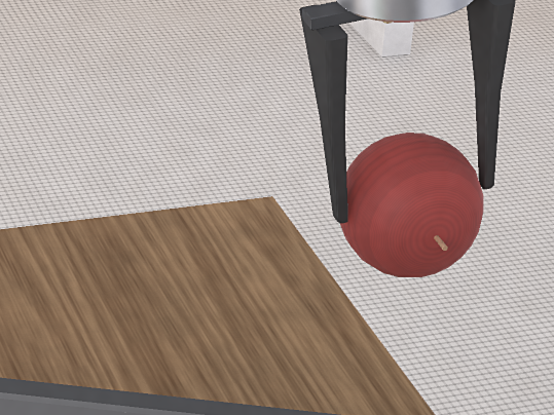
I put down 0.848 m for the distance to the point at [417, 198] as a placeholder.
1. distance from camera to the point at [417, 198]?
Approx. 0.867 m.
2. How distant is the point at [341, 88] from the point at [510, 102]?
Approx. 2.615 m.
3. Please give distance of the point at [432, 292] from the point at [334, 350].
Approx. 1.499 m.
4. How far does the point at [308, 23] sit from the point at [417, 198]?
Approx. 0.1 m.
